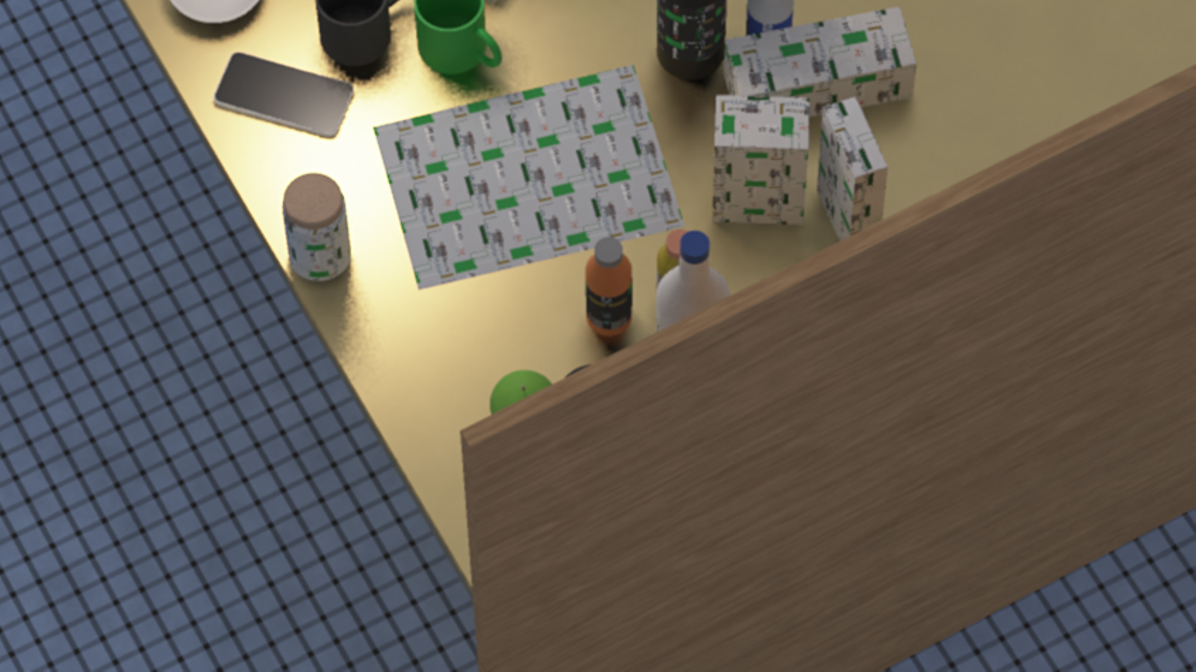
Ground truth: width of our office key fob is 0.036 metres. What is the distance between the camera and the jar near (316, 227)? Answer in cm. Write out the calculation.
Actual size ≈ 6.6 cm
Endpoints: (285, 230), (347, 222)
Size in the image = sqrt((347 - 285)^2 + (230 - 222)^2) = 63 px
Focal length ≈ 4440 px
Distance = focal length * actual size / size in the image = 4440 * 6.6 / 63 = 465.1 cm
